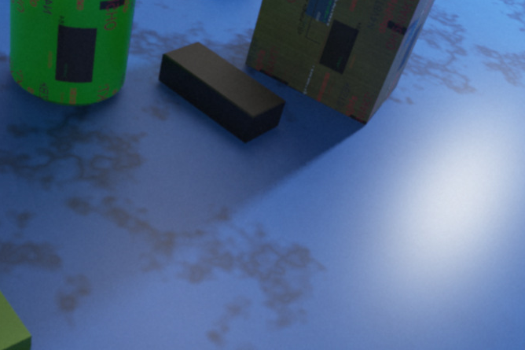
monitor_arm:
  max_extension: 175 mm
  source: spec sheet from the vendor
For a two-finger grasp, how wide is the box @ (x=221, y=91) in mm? 36
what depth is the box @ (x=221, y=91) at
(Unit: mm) 392
